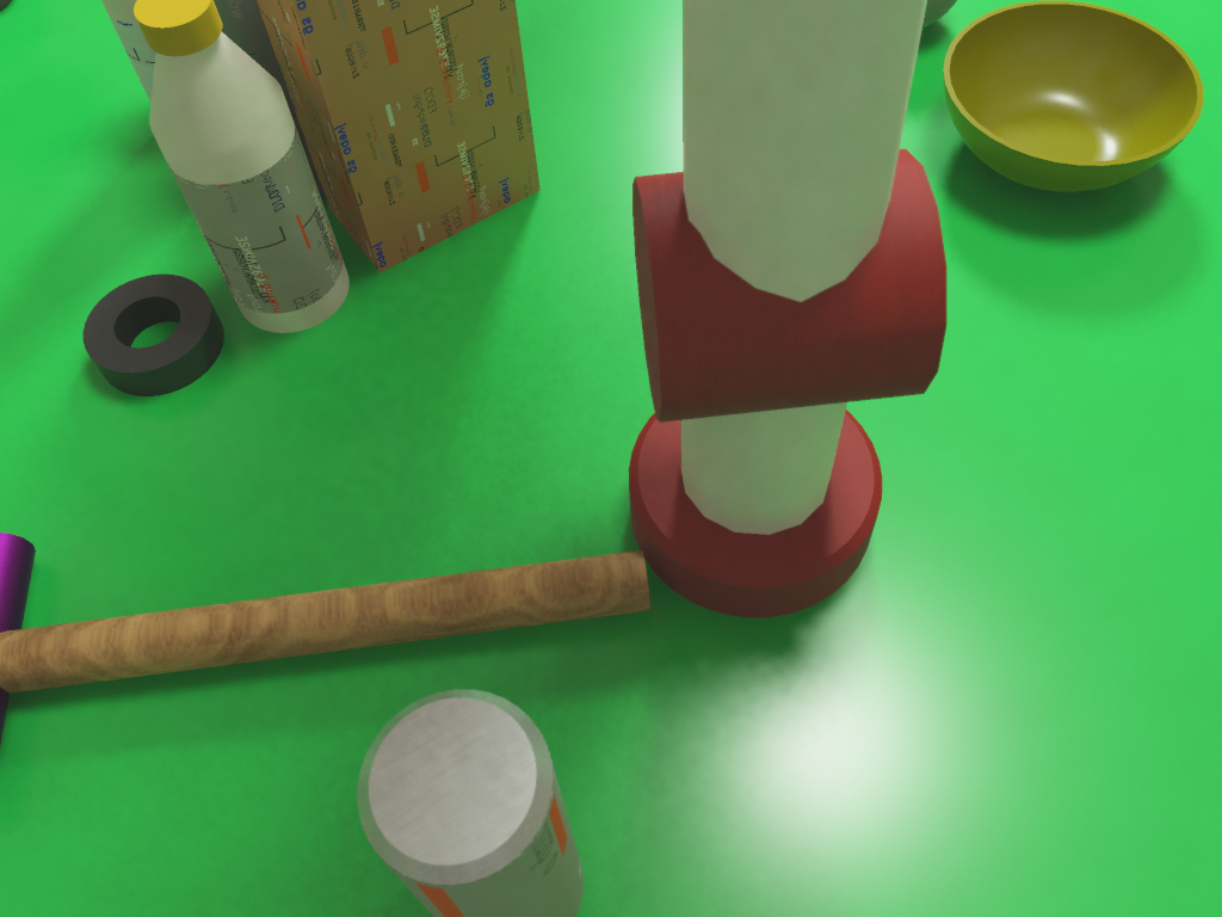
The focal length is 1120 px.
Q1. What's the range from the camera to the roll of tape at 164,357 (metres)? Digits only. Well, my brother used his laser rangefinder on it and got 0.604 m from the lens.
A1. 0.604

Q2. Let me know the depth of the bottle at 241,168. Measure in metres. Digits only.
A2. 0.538

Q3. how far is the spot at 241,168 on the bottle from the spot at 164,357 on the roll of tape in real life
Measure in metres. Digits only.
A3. 0.125

